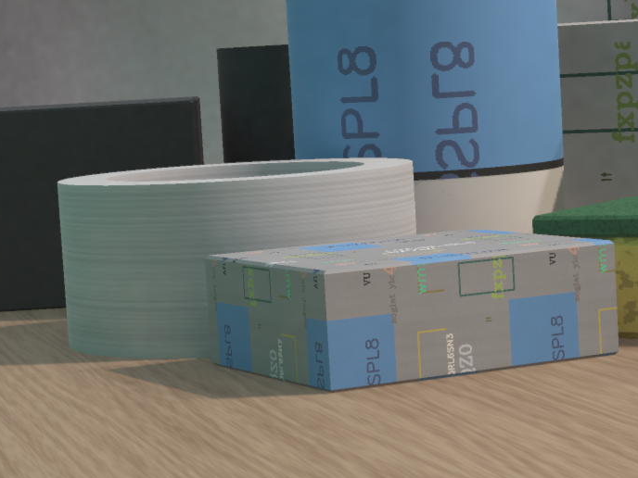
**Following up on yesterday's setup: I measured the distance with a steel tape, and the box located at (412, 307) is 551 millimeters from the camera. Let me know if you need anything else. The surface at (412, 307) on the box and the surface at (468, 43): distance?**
172 millimeters

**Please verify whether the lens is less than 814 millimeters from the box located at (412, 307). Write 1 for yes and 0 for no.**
1

